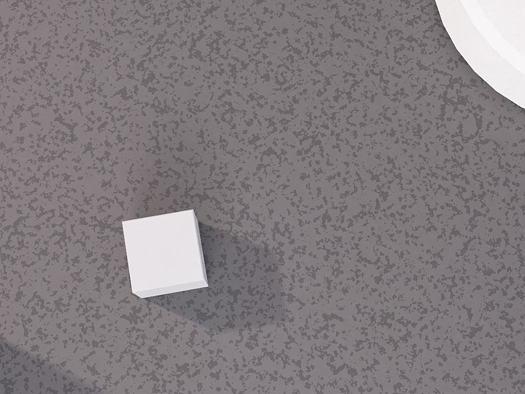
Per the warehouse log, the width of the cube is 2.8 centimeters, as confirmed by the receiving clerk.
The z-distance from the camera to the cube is 31.5 centimeters.
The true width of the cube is 2.8 centimeters.
